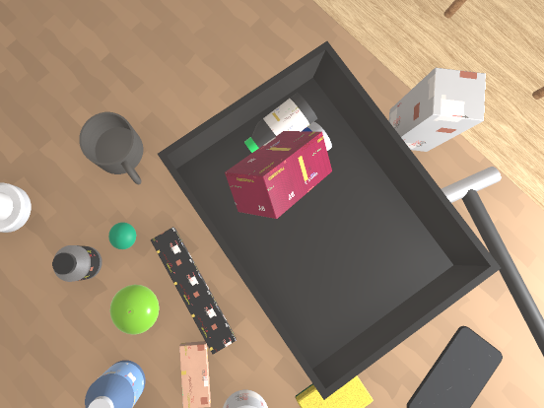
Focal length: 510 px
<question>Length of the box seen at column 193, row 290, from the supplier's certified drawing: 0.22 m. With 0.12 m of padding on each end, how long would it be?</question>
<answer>0.46 m</answer>
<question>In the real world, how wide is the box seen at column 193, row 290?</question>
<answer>approx. 0.05 m</answer>
